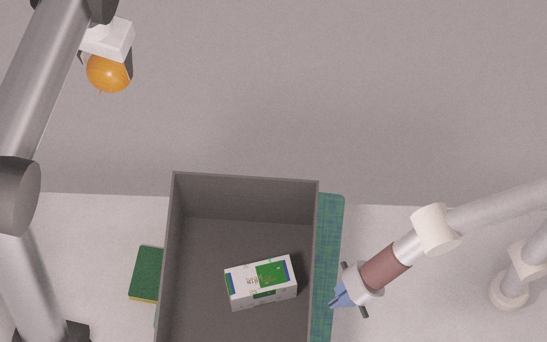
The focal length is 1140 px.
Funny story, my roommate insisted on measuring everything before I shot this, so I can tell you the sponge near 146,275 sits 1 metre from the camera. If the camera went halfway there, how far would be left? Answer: That comes to 0.5 metres.
